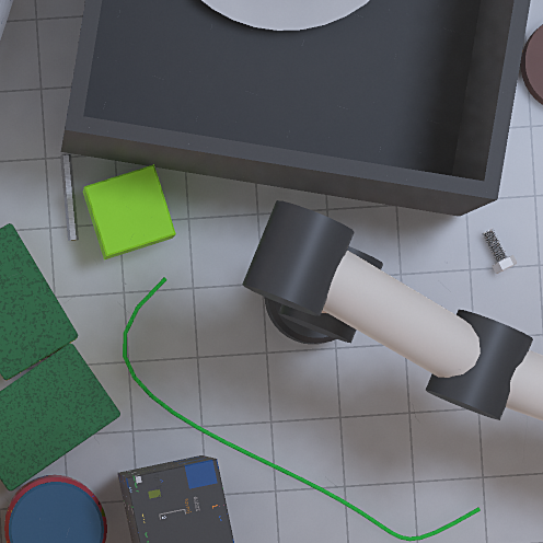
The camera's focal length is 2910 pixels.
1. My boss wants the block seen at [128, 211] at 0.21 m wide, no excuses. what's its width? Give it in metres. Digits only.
0.05
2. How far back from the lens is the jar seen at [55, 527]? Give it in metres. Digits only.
2.06
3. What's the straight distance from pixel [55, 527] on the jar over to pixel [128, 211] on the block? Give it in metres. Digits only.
0.24
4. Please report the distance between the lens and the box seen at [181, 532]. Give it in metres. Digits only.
2
